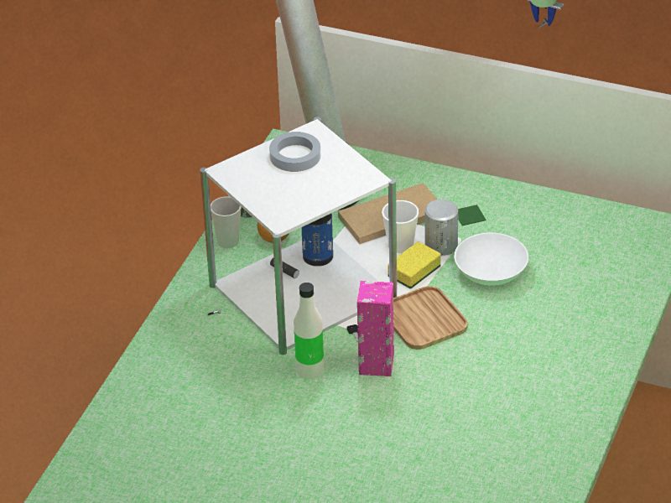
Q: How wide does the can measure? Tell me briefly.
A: The can has a width of 0.07m.
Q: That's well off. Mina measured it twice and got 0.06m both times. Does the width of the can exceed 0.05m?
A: yep
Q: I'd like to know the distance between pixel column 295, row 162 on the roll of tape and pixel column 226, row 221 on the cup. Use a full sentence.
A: The segment joining pixel column 295, row 162 on the roll of tape and pixel column 226, row 221 on the cup has a length of 0.29m.
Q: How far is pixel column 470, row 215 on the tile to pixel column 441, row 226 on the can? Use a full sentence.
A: Between pixel column 470, row 215 on the tile and pixel column 441, row 226 on the can, the distance is 0.15m.
